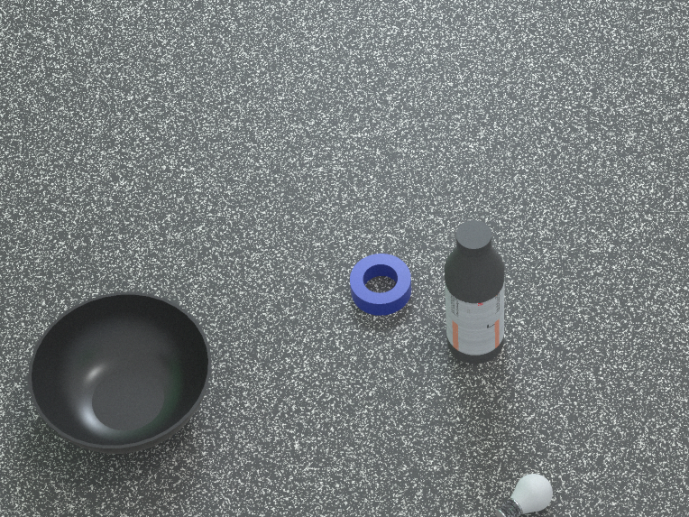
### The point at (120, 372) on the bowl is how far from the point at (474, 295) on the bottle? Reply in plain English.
About 0.34 m apart.

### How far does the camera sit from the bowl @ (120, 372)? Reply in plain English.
It's roughly 1.98 m from the lens.

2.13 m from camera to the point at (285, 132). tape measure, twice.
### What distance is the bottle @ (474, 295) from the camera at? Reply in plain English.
Depth: 1.87 m.

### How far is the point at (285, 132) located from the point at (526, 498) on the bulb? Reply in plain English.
It comes to 0.48 m.

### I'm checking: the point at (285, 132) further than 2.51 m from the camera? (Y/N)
N

